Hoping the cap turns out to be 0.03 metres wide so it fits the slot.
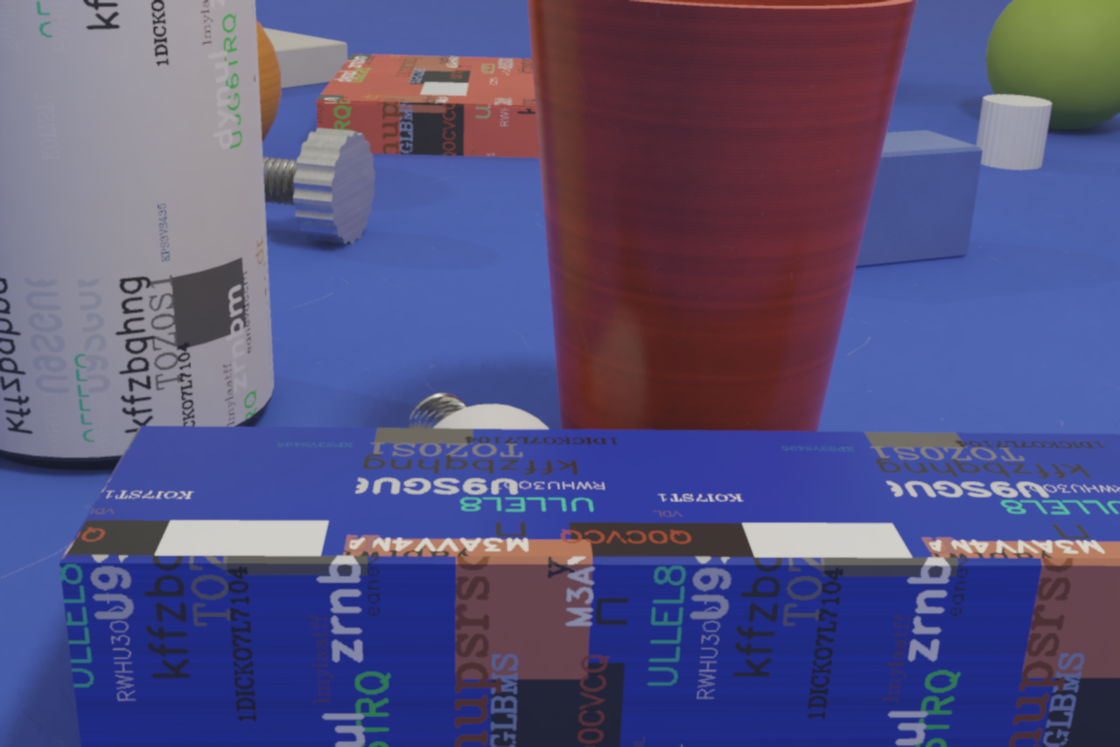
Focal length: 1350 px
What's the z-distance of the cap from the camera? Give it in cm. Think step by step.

Real size ≈ 2.9 cm
Opposite edges: (979, 127), (1046, 137)
Apparent size = √((1046 - 979)² + (137 - 127)²) = 68 px
Depth = focal length × real size / apparent size = 1350 × 2.9 / 68 = 57.6 cm
